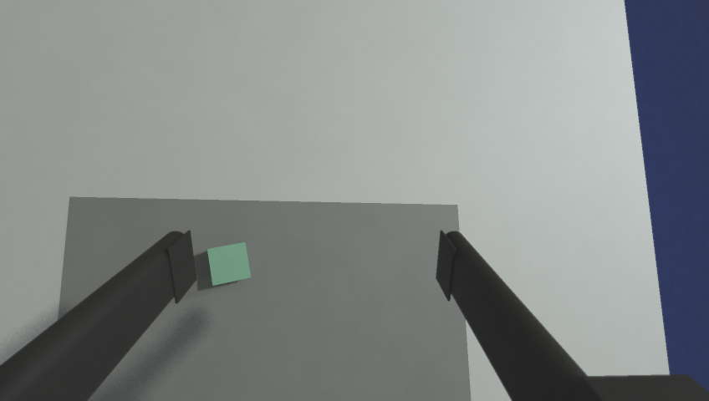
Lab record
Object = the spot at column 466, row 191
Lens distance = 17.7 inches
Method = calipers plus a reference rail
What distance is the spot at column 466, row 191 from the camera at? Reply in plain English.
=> Depth: 17.7 inches.
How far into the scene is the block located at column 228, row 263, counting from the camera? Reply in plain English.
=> The camera is 12.4 inches from the block located at column 228, row 263.
